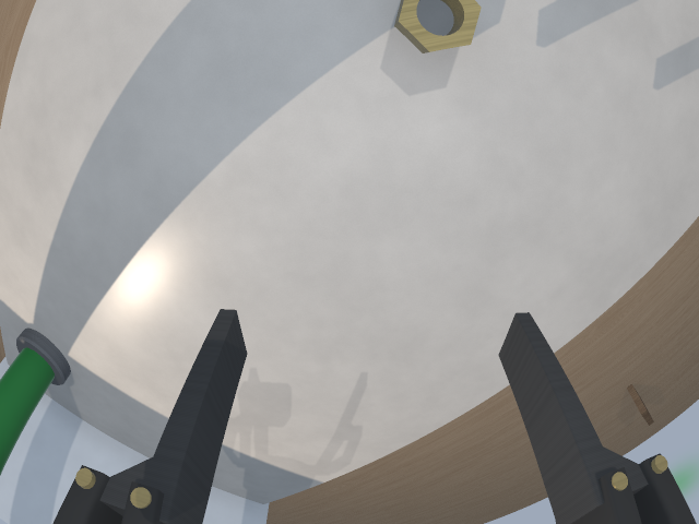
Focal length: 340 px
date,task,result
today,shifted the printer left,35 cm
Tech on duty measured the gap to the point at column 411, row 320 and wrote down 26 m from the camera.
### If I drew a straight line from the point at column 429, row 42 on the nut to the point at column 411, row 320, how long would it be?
~19.7 cm.

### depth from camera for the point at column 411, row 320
It looks closer to 26.4 cm, so I'd double-check that 26 m.

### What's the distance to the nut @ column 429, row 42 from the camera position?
~14.3 cm.

